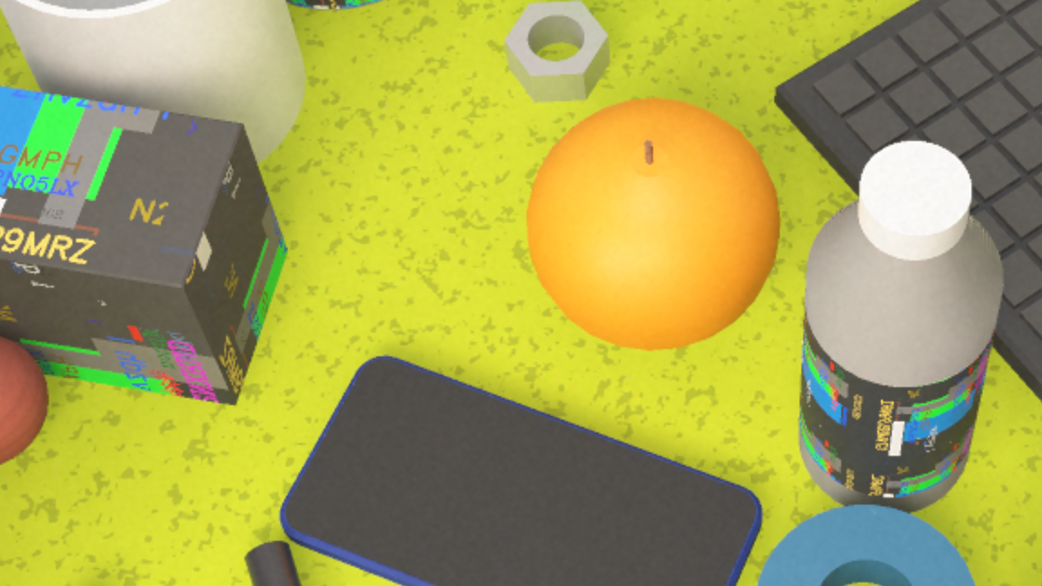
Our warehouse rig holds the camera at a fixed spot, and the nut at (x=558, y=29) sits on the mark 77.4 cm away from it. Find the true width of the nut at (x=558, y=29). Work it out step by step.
Depth = 77.4 cm (from the question)
Edges: (507, 54), (608, 48)
Size in the image = sqrt((608 - 507)**2 + (54 - 48)**2) = 101 px
Focal length ~ 2170 px
True size = depth * size in the image / focal length = 77.4 * 101 / 2170 = 3.6 cm
